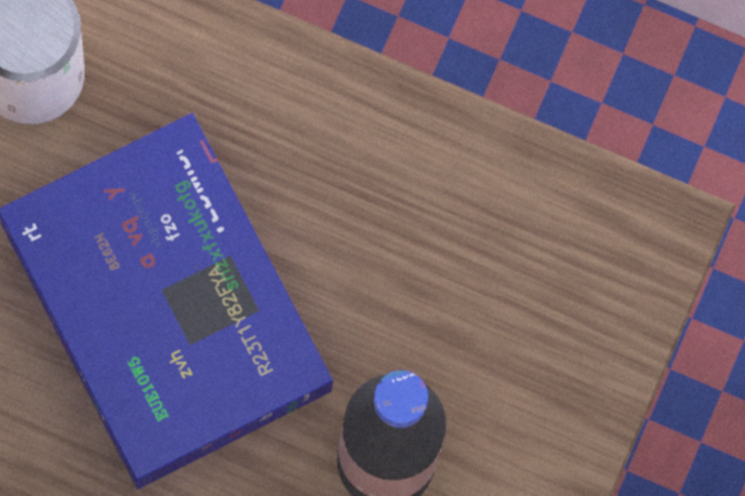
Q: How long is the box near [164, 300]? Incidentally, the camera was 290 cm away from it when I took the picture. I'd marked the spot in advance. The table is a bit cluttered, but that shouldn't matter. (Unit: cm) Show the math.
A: Depth = 290.0 cm (given)
Endpoints: (94, 161), (236, 439)
Size in the image = sqrt((236 - 94)**2 + (439 - 161)**2) = 312 px
Focal length ~ 5010 px
True size = depth * size in the image / focal length = 290.0 * 312 / 5010 = 18.1 cm
